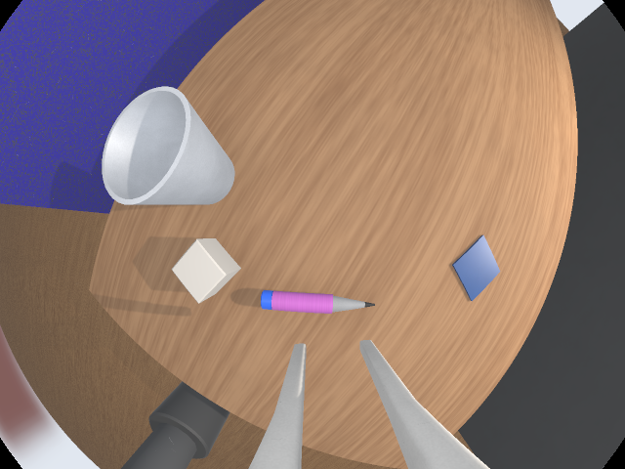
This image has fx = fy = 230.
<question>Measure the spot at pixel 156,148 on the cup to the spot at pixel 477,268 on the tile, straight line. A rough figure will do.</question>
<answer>roughly 0.3 m</answer>
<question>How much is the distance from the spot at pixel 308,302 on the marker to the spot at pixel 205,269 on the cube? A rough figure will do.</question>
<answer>It comes to 0.08 m.</answer>
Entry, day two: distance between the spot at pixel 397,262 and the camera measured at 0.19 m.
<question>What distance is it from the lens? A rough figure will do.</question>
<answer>The stated value is 0.19 m.</answer>
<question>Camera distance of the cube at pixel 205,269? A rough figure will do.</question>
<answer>0.16 m.</answer>
